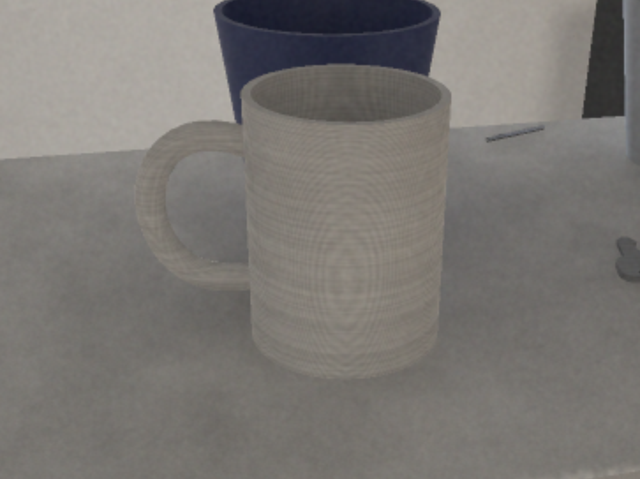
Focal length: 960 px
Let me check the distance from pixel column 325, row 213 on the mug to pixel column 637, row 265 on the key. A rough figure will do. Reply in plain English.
Close to 6 inches.
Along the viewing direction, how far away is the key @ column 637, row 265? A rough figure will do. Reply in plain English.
The key @ column 637, row 265 sits about 15 inches away.
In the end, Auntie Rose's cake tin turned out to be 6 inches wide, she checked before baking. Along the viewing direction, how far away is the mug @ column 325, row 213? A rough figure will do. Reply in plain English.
Depth: 11 inches.
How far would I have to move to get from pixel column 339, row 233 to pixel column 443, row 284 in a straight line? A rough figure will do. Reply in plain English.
It comes to 4 inches.
